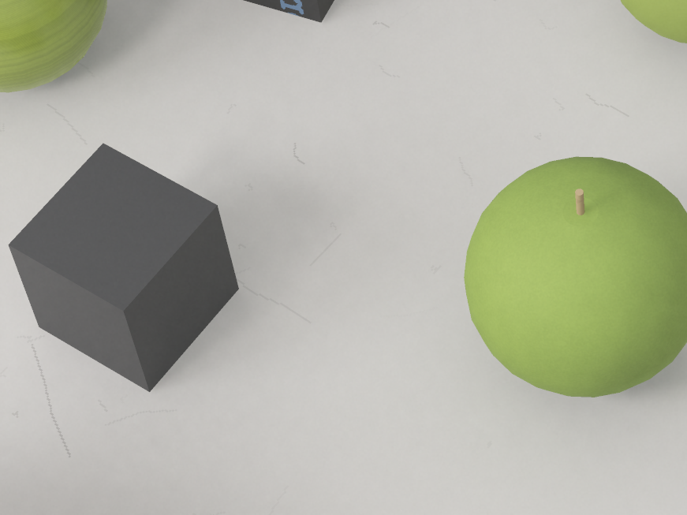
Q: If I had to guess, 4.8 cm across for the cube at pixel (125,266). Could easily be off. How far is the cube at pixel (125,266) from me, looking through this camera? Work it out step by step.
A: Actual span ≈ 6.6 cm
Opposite edges: (50, 199), (202, 330)
Span in pixels = √((202 − 50)² + (330 − 199)²) = 201 px
Focal length ≈ 2610 px
Distance = focal length × actual span / span in pixels = 2610 × 6.6 / 201 = 85.7 cm
